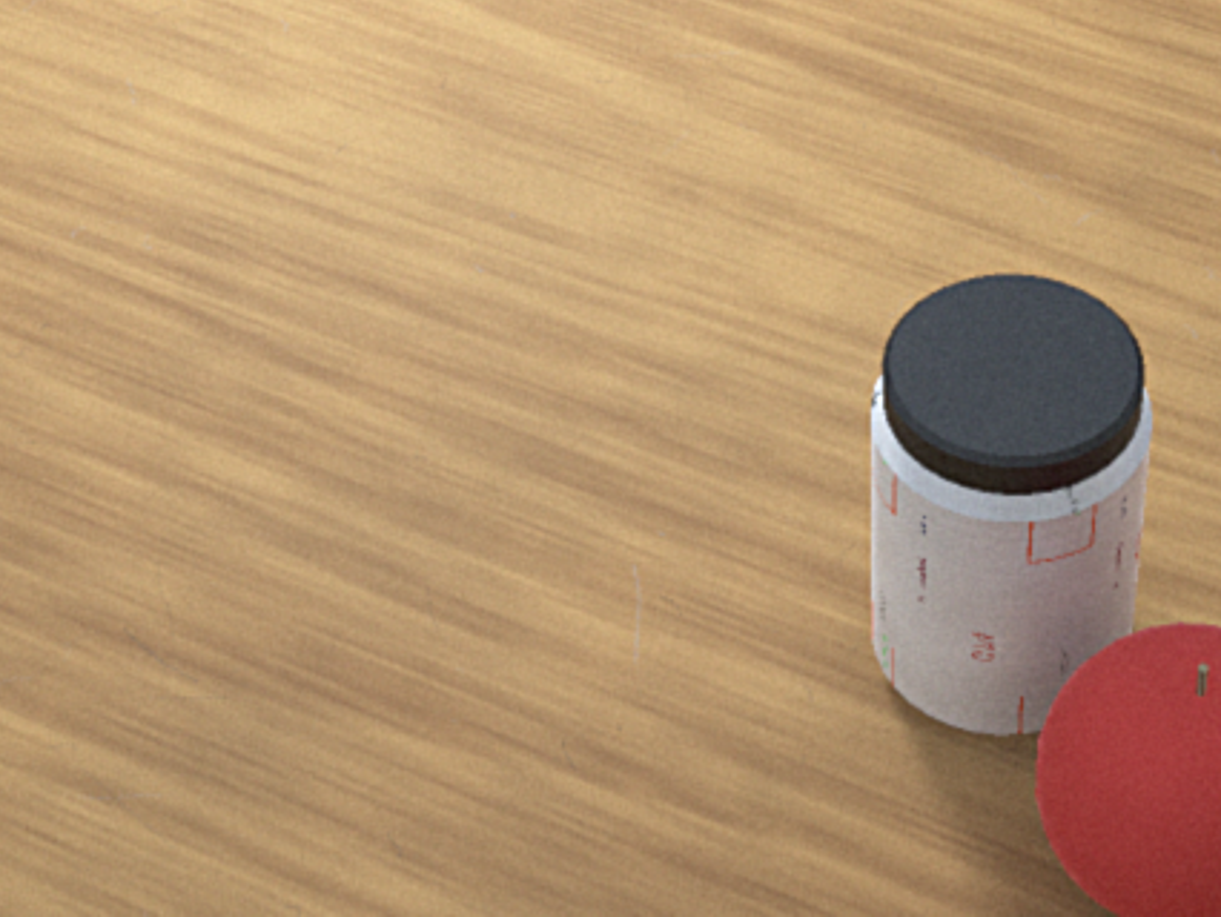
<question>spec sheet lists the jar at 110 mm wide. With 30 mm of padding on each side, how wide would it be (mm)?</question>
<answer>That would be 170 mm.</answer>
